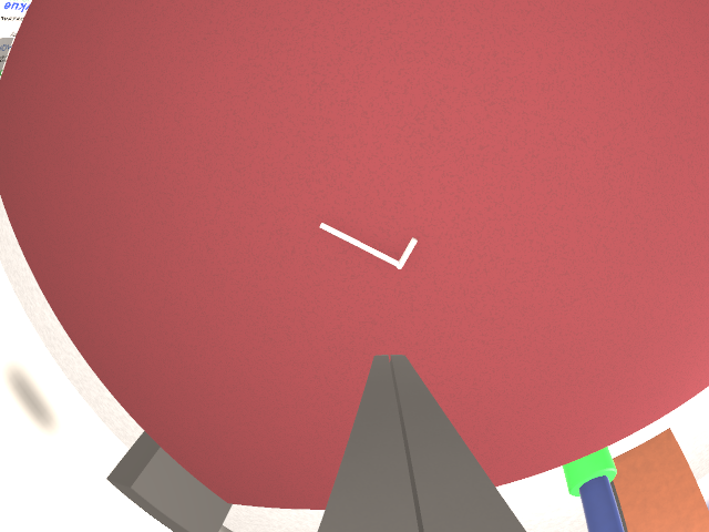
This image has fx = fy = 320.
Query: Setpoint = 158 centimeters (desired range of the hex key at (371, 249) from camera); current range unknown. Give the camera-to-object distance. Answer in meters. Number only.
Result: 0.263
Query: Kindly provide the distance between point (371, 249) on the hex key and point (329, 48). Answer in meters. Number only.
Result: 0.17
